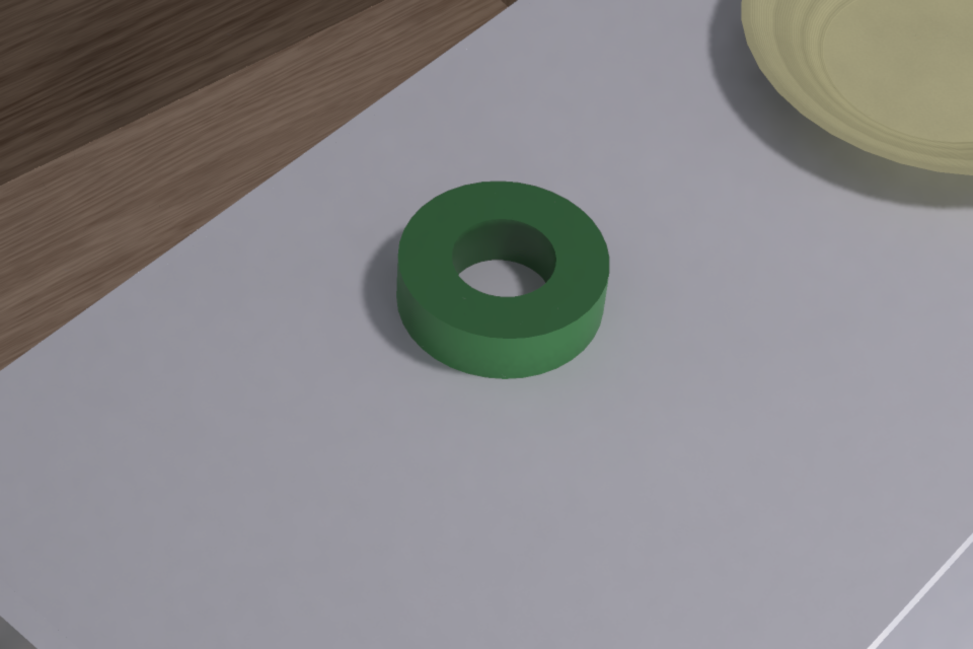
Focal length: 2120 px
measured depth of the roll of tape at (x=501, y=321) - 63.1 cm
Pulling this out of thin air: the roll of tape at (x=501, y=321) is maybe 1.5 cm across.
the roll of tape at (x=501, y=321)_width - 6.3 cm
